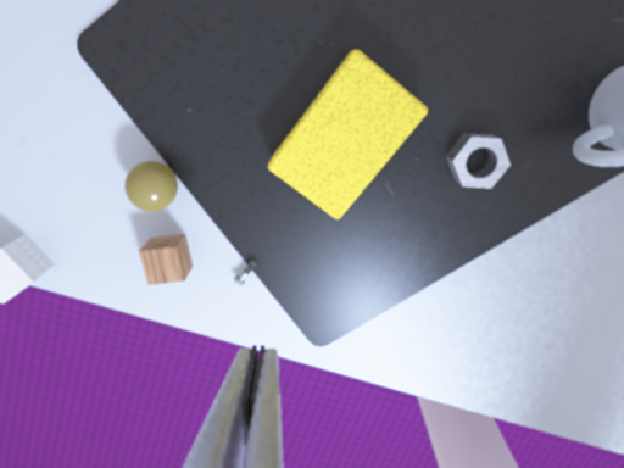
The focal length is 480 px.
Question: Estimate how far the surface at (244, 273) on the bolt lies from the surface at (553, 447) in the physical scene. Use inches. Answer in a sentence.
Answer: Going straight from the surface at (244, 273) on the bolt to the surface at (553, 447) covers 49.5 inches.

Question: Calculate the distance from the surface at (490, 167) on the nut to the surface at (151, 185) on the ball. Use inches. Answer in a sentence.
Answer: The vector from the surface at (490, 167) on the nut to the surface at (151, 185) on the ball has a length of 10.3 inches.

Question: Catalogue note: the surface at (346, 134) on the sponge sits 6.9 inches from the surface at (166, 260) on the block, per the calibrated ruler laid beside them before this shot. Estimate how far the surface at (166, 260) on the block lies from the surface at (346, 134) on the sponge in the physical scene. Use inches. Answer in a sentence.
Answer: Taking depth into account, the surface at (346, 134) on the sponge and the surface at (166, 260) on the block are 6.9 inches apart.

